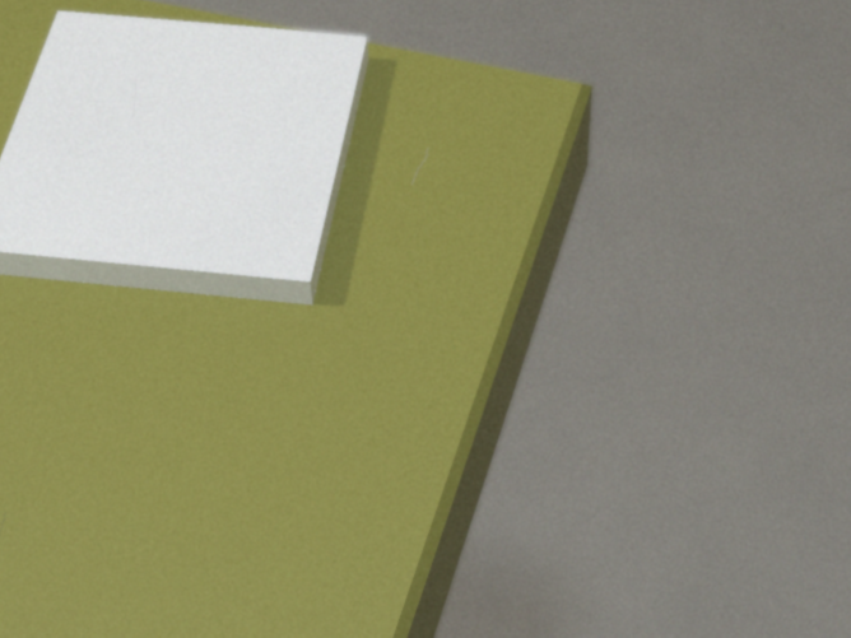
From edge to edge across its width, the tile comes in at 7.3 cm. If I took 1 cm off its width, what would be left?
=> 6.3 cm
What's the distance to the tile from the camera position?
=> 42.4 cm
